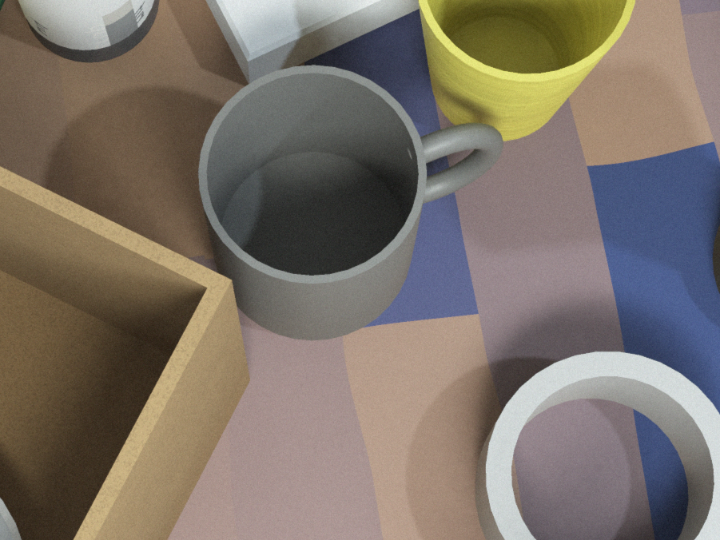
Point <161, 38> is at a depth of 77 cm.
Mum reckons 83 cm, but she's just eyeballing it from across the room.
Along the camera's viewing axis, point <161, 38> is 77 cm out.
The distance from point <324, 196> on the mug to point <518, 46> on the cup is 11 cm.
